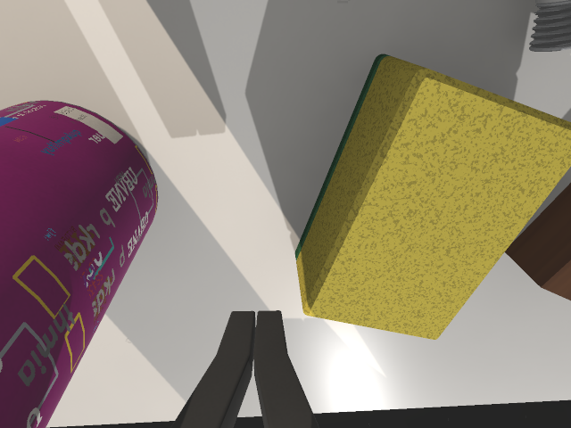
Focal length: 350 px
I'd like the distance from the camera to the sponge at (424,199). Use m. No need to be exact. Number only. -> 0.11
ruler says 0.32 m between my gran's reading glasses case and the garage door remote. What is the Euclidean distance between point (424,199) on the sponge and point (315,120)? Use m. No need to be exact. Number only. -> 0.05
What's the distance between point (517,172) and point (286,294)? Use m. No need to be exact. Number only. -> 0.11
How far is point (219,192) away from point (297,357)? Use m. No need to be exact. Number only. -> 0.11
